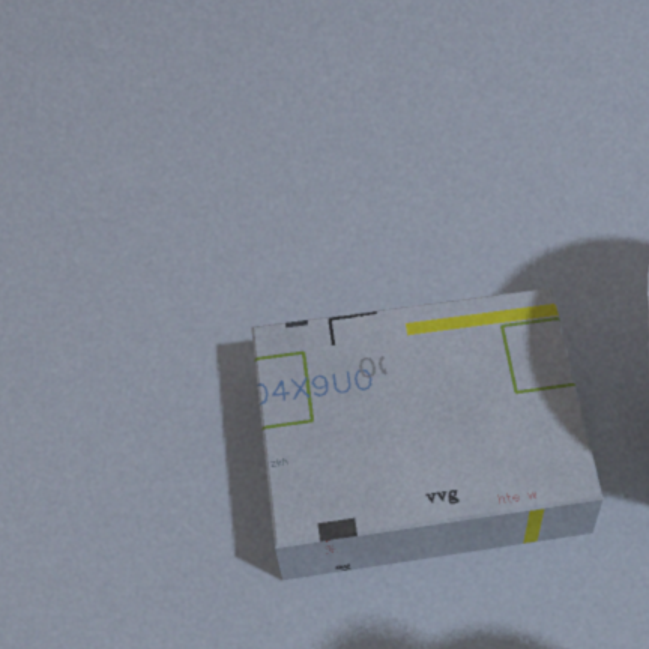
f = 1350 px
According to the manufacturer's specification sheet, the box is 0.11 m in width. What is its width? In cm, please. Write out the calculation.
Physical size = 11.0 cm (as stated)
Answer: 11.0 cm
